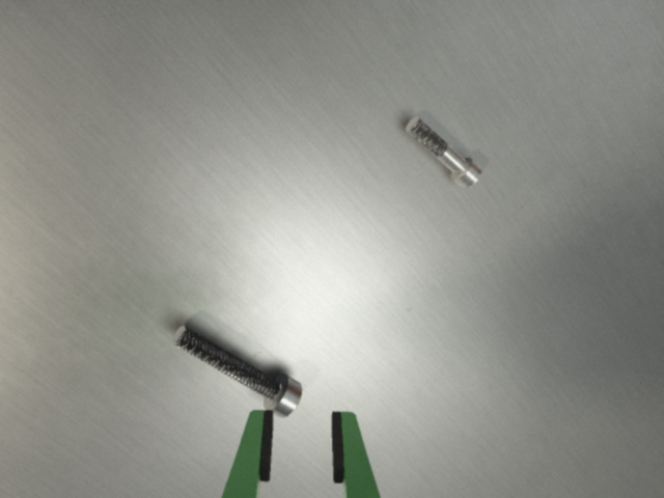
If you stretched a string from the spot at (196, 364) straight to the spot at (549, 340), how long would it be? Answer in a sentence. The vector from the spot at (196, 364) to the spot at (549, 340) has a length of 117 mm.
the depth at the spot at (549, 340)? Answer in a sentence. Seen from the camera, the spot at (549, 340) lies at a depth of 215 mm.
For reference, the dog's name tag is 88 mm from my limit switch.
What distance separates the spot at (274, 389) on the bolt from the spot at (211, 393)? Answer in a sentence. Measured in 3D, the distance from the spot at (274, 389) on the bolt to the spot at (211, 393) is 19 mm.
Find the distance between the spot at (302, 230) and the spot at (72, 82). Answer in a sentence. The vector from the spot at (302, 230) to the spot at (72, 82) has a length of 70 mm.
